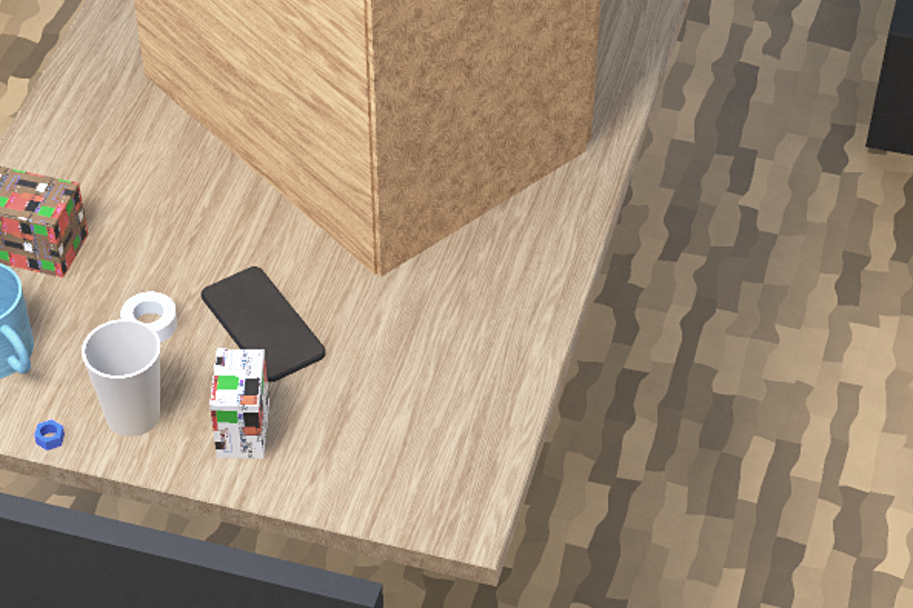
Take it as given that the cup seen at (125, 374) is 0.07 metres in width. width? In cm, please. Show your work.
Real size = 7.0 cm (as stated)
So the width is 7.0 cm.
